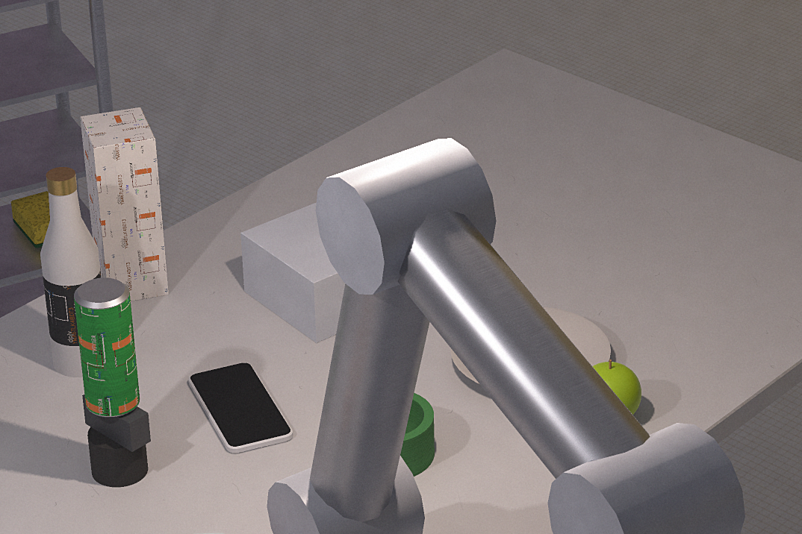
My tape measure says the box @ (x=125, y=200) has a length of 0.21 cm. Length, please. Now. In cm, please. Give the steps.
0.21 cm can't be right, so I'll go by the picture.
Distance ≈ 272.6 cm
Opposite edges: (115, 111), (135, 299)
Apparent size = √((135 − 115)² + (299 − 111)²) = 189 px
Focal length ≈ 2480 px
Real size = distance × apparent size ÷ focal length = 272.6 × 189 ÷ 2480 = 20.8 cm
